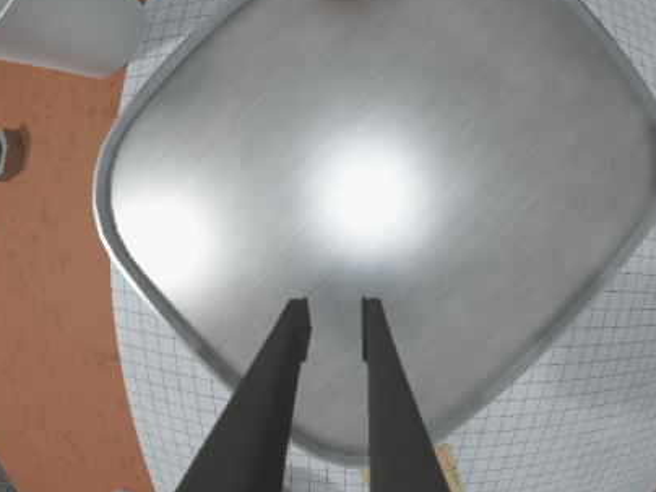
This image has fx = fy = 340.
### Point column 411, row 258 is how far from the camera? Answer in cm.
The distance from the camera to point column 411, row 258 is 14.9 cm.

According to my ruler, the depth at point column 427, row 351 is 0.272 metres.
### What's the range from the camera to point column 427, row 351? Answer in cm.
The camera is separated from point column 427, row 351 by 27.2 cm.

